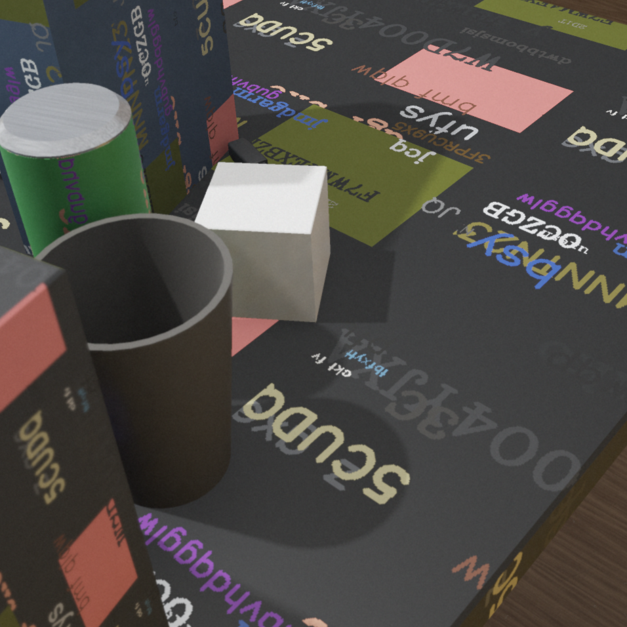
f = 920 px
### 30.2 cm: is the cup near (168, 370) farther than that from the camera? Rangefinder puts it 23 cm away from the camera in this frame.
no

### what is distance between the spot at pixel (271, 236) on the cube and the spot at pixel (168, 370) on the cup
9.1 cm

